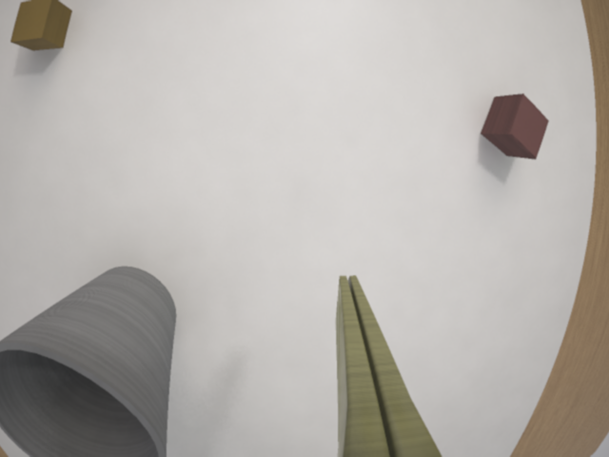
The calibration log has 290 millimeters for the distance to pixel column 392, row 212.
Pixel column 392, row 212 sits 290 millimeters from the camera.
